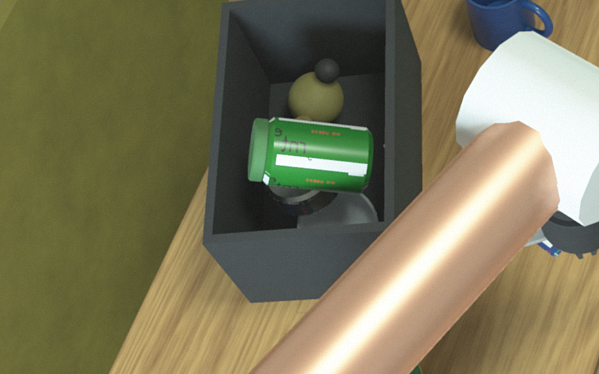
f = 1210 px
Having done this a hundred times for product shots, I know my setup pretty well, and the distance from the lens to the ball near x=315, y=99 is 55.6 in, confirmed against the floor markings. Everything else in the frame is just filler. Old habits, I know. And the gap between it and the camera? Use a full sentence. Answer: The camera is separated from the ball near x=315, y=99 by 55.6 in.
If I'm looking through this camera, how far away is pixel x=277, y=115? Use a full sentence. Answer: Along the camera's viewing axis, pixel x=277, y=115 is 58.6 in out.
